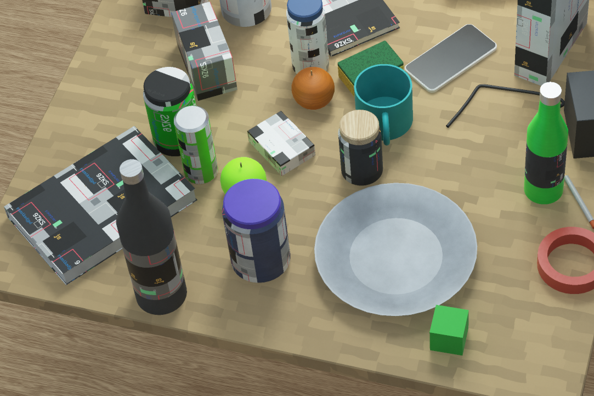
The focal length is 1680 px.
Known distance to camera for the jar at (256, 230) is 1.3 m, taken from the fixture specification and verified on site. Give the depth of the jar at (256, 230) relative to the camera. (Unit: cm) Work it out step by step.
Depth = 130.0 cm (your figure)
No estimate is needed, so the answer is 130.0 cm.
